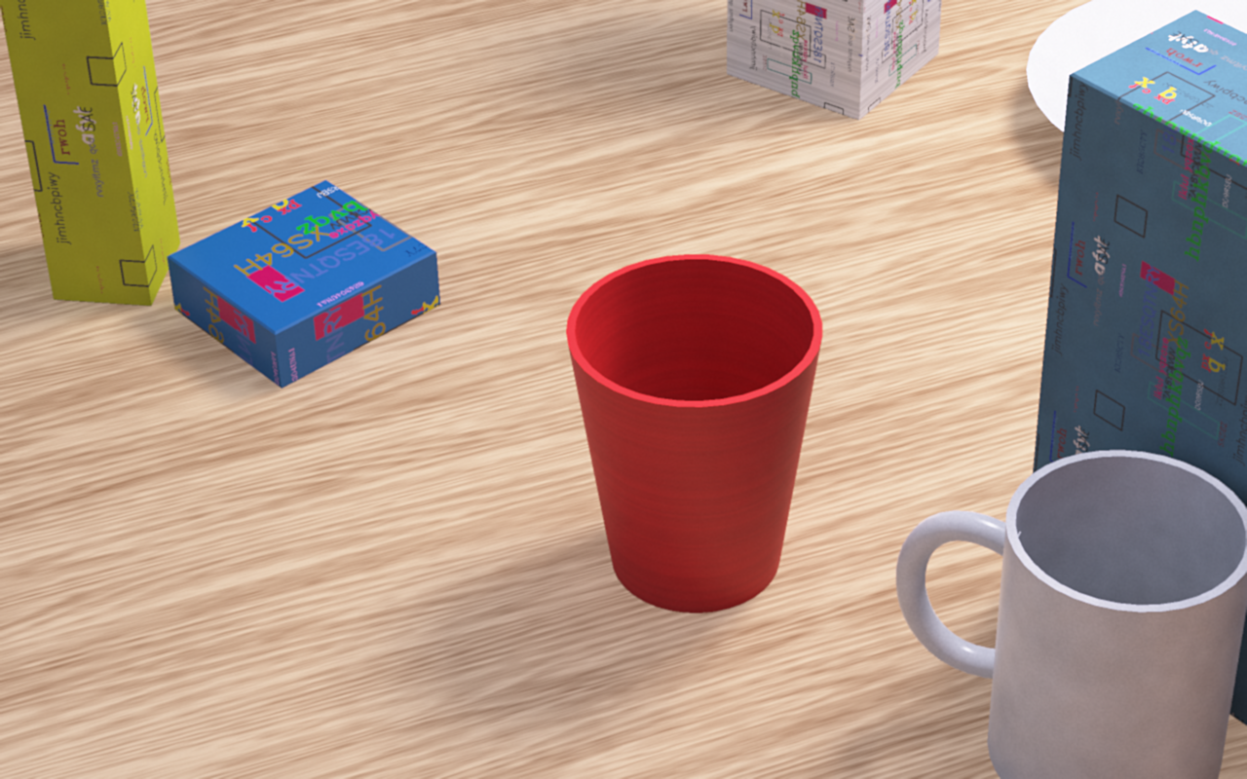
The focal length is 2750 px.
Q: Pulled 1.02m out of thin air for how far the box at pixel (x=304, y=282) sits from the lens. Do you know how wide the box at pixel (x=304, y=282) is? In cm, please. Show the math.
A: Depth ≈ 110.6 cm
Opposite edges: (205, 331), (405, 231)
Size in the image = √((405 − 205)² + (331 − 231)²) = 224 px
True size = depth × size in the image / focal length = 110.6 × 224 / 2750 = 9.0 cm
